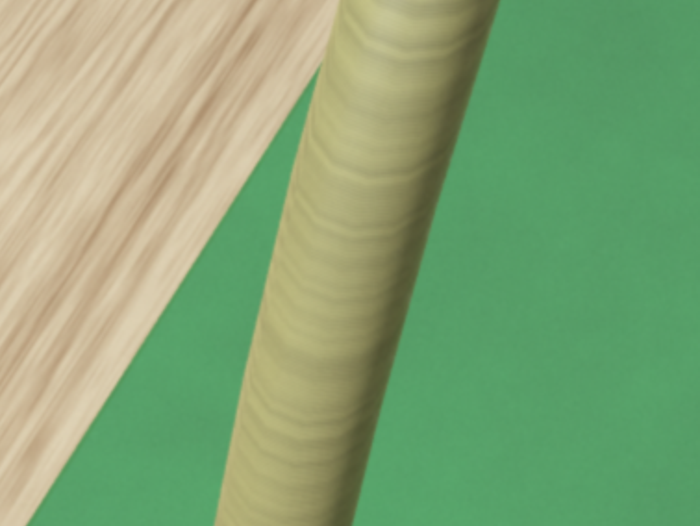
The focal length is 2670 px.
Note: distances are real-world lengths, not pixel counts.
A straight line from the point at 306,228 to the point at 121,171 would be 128.1 centimetres long.
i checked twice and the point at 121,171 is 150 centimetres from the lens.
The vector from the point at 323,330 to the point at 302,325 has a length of 0.2 centimetres.
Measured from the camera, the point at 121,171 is 150 centimetres away.
